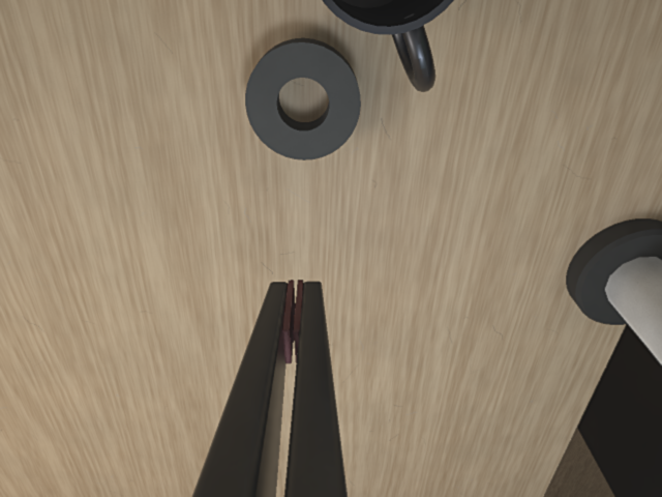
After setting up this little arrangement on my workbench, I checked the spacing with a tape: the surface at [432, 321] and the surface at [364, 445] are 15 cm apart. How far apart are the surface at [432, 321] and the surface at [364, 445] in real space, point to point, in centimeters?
15 cm.

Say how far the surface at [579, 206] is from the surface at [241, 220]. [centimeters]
Roughly 21 cm.

